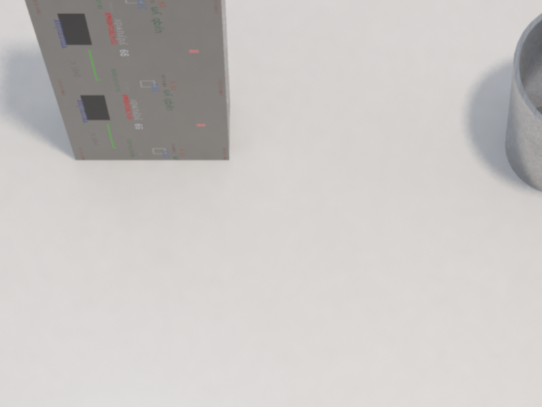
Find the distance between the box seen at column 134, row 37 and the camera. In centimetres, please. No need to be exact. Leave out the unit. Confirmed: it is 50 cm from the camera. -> 50
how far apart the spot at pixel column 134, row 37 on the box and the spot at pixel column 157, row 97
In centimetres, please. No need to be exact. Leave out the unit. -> 5
